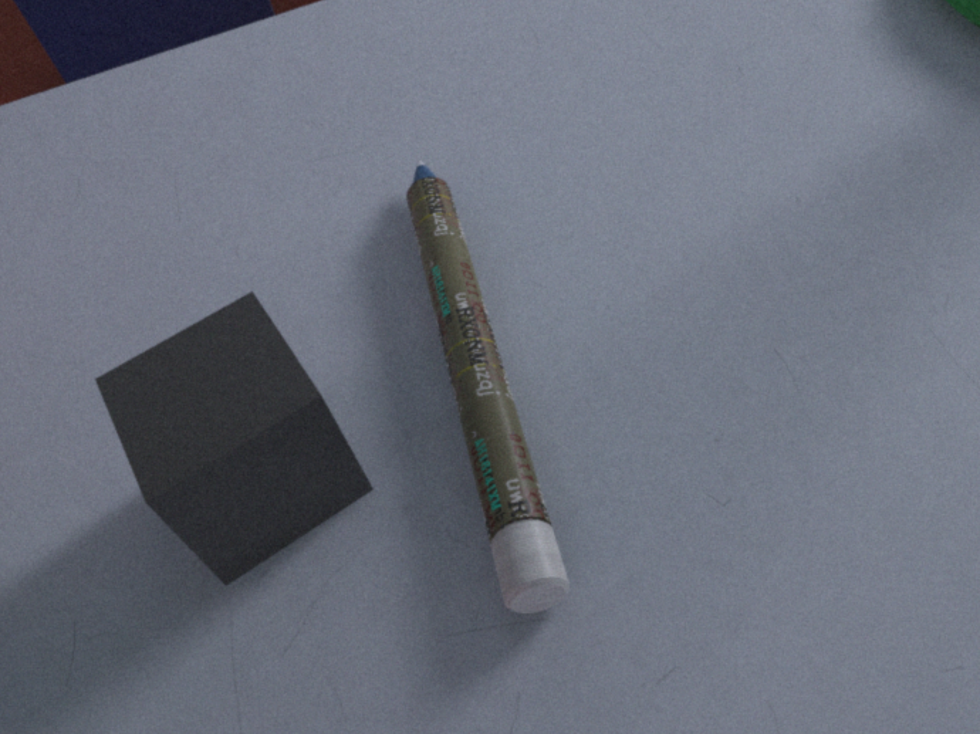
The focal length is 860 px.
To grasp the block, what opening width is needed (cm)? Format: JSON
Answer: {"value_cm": 3.6}
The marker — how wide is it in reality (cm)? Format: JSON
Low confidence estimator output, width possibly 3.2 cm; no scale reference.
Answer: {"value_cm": 1.2}
